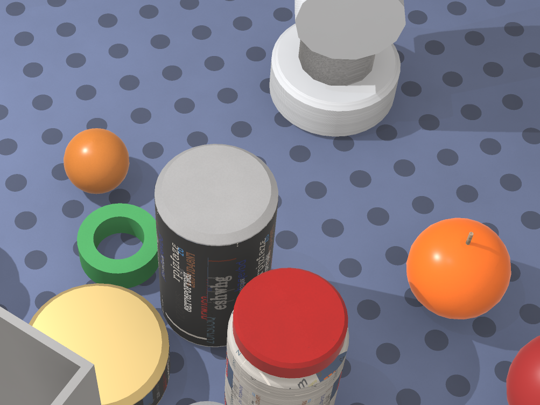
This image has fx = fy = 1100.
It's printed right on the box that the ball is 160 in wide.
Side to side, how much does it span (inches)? 160 in can't be right. It looks like about 1.6 in.
